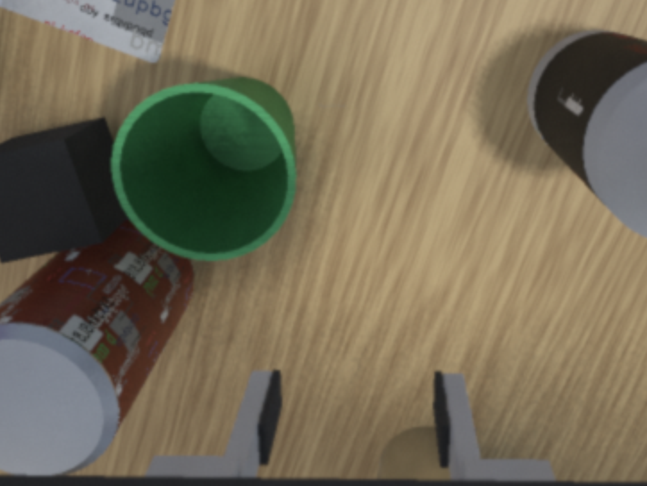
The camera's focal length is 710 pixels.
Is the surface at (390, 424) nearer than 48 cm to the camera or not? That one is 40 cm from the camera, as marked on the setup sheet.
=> yes
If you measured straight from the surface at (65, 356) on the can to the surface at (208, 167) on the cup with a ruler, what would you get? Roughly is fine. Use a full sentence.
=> As the crow flies, the surface at (65, 356) on the can to the surface at (208, 167) on the cup is 12 cm.
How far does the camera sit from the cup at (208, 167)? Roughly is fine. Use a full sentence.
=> The cup at (208, 167) is at a depth of 34 cm.
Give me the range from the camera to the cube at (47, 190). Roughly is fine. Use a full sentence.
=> The distance between the lens and the cube at (47, 190) is 31 cm.
